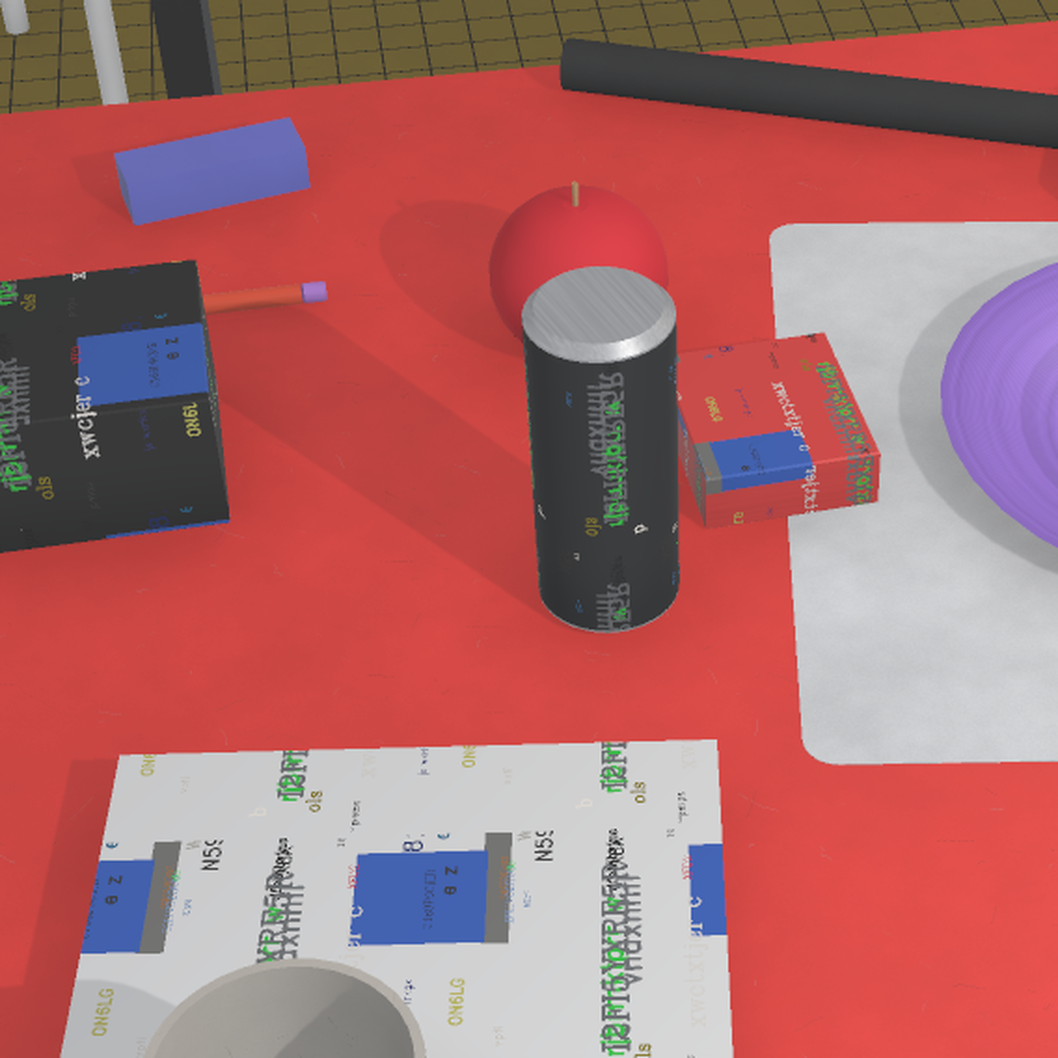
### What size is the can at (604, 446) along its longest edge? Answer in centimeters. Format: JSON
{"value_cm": 13.8}

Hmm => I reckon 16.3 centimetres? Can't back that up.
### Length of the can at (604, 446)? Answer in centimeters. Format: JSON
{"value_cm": 13.8}

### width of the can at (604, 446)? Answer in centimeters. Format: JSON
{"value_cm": 5.1}

